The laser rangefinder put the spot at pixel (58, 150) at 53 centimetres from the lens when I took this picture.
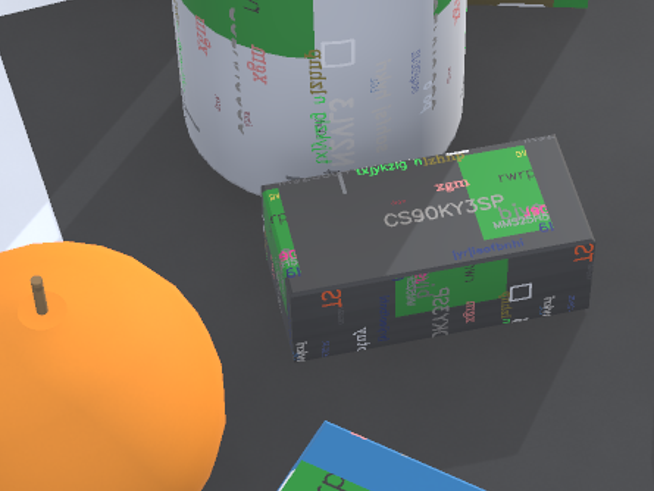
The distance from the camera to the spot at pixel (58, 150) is 53 centimetres.
